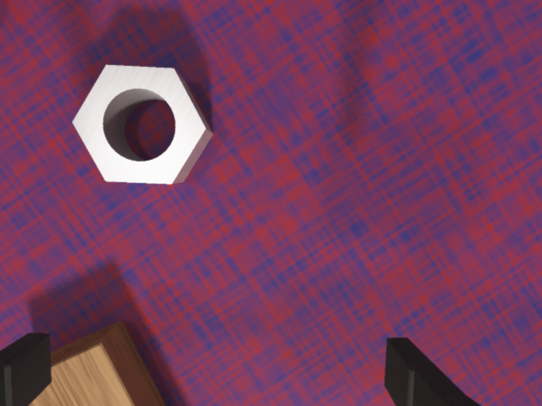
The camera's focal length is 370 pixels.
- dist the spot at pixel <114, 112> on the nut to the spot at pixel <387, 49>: 10.5 cm
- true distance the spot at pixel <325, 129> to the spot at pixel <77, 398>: 13.5 cm
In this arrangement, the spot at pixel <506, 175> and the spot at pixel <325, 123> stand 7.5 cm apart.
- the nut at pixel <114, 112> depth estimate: 12.8 cm
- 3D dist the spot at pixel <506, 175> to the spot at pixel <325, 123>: 7.5 cm
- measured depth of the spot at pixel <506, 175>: 14.7 cm
